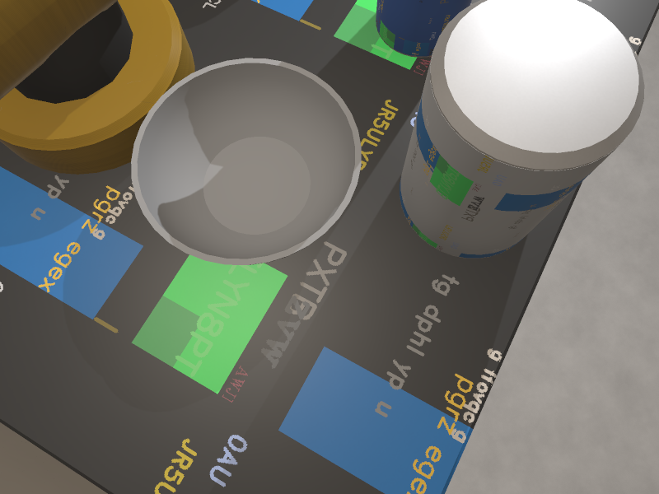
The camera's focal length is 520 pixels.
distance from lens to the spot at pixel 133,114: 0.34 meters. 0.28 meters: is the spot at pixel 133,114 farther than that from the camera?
Yes.
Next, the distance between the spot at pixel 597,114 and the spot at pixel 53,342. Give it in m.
0.34
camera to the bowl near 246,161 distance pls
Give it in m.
0.37
